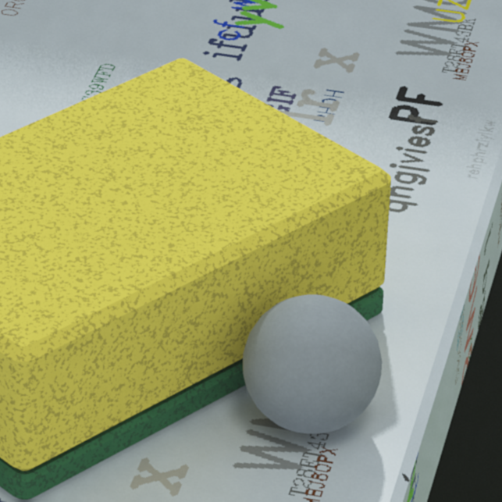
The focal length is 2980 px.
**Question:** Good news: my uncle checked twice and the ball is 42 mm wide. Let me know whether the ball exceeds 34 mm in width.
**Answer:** yes

